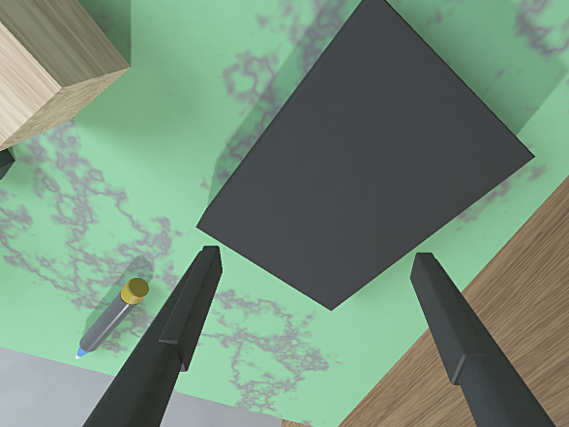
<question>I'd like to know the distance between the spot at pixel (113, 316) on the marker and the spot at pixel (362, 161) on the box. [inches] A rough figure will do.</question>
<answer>9 inches</answer>
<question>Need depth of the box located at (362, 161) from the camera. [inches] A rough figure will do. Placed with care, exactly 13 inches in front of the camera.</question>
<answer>13 inches</answer>
